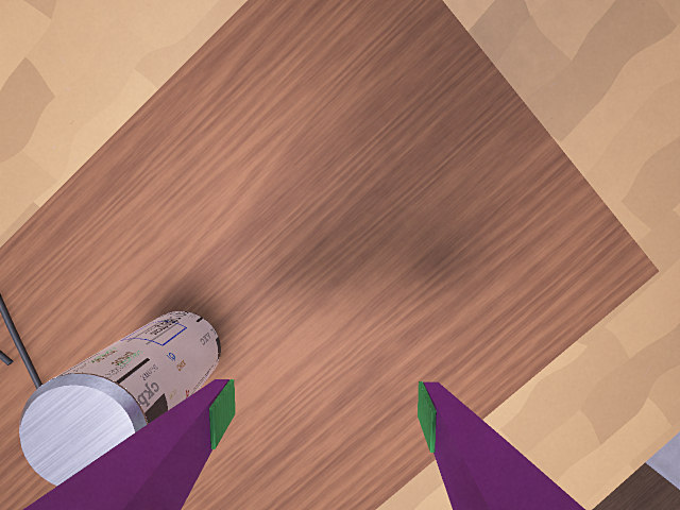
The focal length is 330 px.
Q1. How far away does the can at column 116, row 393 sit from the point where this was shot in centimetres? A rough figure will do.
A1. ~17 cm.

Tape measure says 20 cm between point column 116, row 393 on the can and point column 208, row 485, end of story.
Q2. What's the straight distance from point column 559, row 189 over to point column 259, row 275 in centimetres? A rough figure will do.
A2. ~27 cm.

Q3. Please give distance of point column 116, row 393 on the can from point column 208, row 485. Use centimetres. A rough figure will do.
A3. 20 cm.

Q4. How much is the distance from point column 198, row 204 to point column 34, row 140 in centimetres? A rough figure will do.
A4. ~14 cm.

